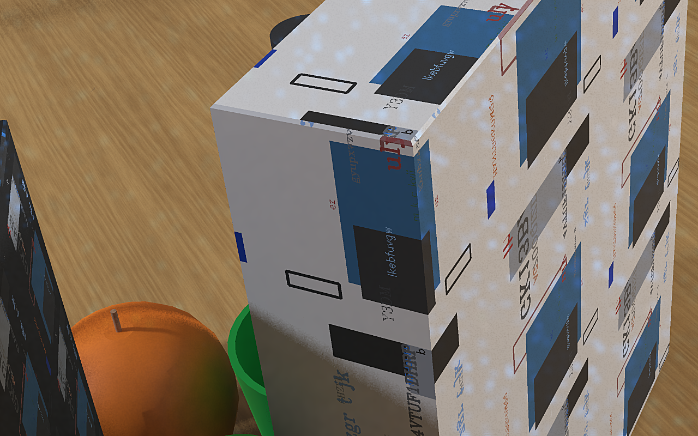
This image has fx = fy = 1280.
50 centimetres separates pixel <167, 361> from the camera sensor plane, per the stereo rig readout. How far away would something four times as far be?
200 centimetres
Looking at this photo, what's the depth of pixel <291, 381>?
Approx. 34.2 centimetres
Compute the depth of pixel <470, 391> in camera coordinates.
Approx. 34.1 centimetres
